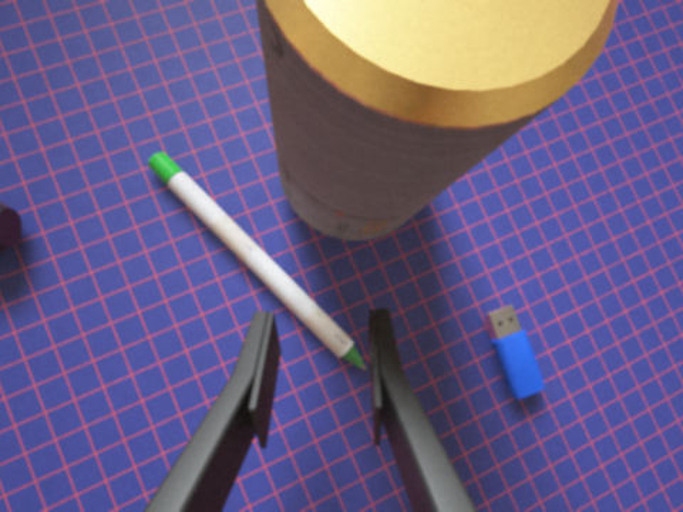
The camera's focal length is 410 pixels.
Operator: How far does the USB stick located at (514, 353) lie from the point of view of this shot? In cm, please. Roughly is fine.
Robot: 17
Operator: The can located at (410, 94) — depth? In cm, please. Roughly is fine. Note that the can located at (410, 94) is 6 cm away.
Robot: 6
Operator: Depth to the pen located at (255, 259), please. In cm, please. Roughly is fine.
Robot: 16
